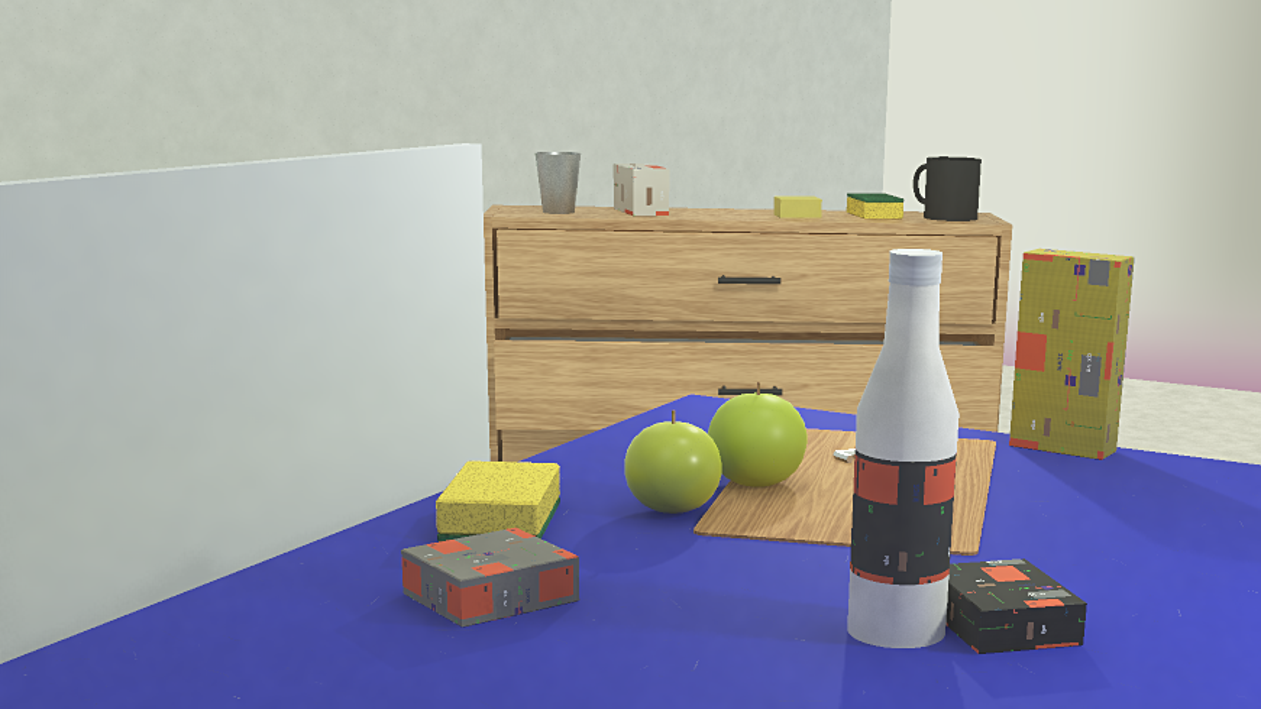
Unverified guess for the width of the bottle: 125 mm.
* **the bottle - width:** 58 mm
